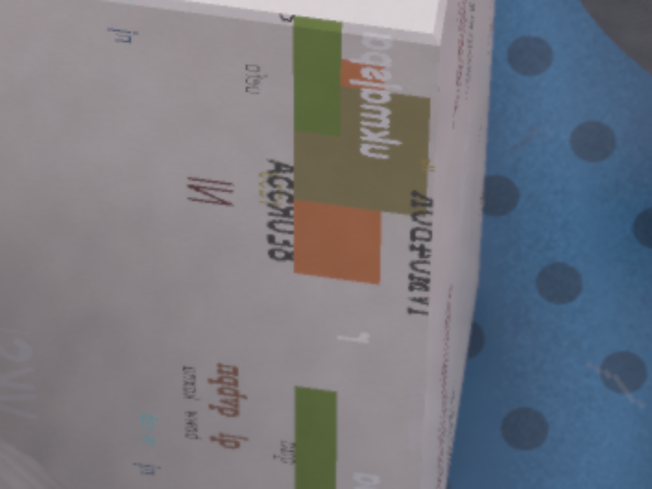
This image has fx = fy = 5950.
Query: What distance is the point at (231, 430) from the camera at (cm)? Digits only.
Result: 66.5
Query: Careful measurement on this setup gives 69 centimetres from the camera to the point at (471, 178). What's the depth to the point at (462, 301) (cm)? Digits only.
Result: 71.2
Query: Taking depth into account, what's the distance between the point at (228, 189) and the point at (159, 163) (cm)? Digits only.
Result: 0.8
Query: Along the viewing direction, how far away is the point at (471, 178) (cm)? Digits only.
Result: 69
